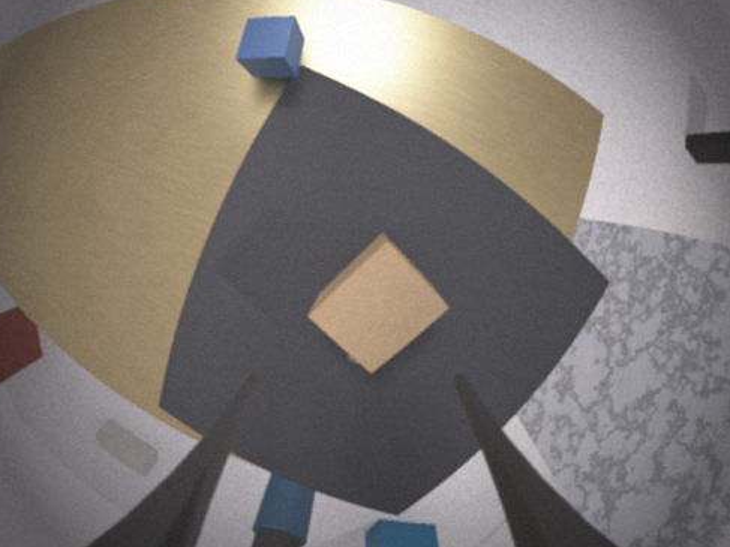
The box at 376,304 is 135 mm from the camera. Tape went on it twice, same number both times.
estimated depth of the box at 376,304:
135 mm
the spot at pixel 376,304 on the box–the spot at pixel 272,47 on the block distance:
144 mm
